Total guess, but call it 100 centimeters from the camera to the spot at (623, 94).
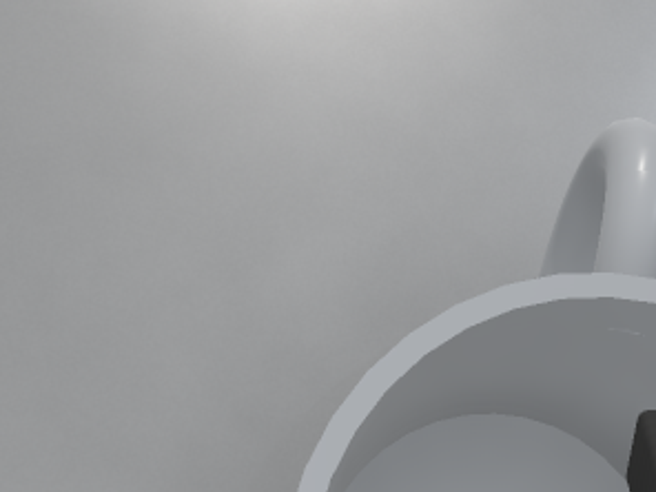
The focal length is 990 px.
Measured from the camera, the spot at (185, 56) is 21.7 centimeters away.
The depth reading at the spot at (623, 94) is 21.6 centimeters.
